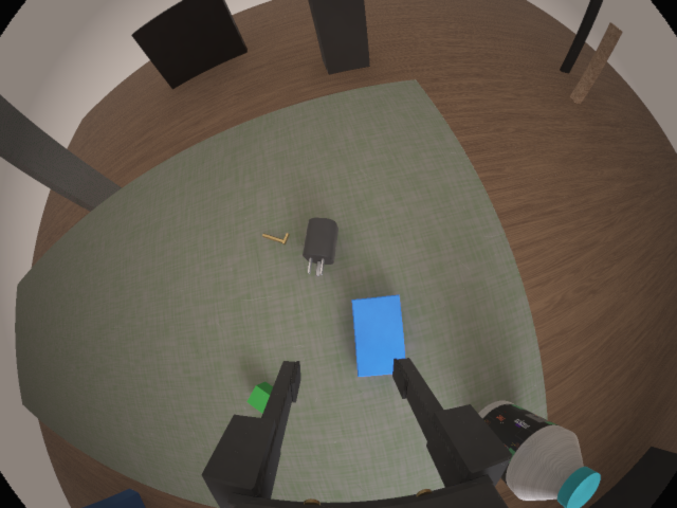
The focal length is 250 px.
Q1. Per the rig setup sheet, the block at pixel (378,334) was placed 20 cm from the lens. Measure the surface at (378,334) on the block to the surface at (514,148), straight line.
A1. About 122.9 cm

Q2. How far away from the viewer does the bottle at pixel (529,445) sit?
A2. About 9.5 cm

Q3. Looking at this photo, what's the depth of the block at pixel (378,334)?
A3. 20 cm

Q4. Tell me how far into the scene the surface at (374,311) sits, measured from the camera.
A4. About 20.6 cm

